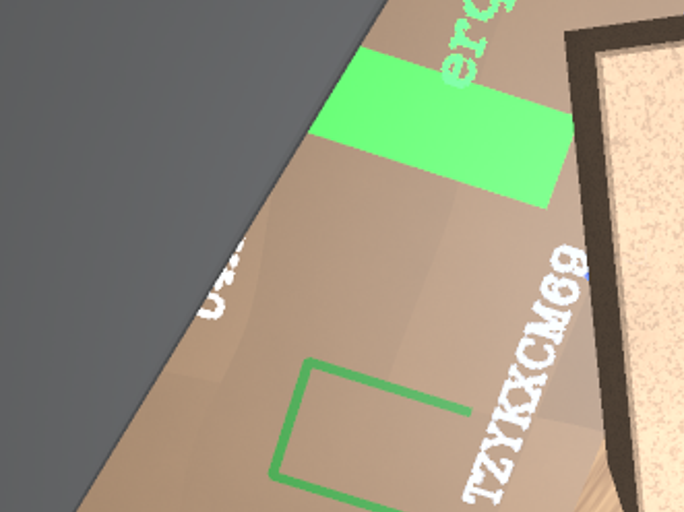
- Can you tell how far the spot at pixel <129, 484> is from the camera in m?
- The spot at pixel <129, 484> sits 0.23 meters from the camera.
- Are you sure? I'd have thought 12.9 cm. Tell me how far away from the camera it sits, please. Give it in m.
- Relative to the camera, the spot at pixel <129, 484> sits at a depth of 0.23 meters.
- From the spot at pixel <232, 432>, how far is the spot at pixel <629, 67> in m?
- As the crow flies, the spot at pixel <232, 432> to the spot at pixel <629, 67> is 0.116 meters.
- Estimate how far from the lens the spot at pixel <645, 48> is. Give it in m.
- The spot at pixel <645, 48> sits 0.153 meters from the camera.
